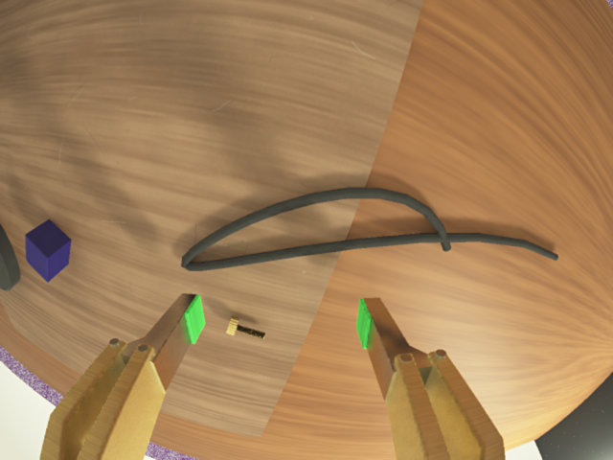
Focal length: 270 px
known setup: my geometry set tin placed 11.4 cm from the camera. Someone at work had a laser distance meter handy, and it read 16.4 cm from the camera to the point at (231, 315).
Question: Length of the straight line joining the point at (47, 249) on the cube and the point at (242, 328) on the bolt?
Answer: 15 cm

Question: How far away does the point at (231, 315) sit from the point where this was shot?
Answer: 16.4 cm

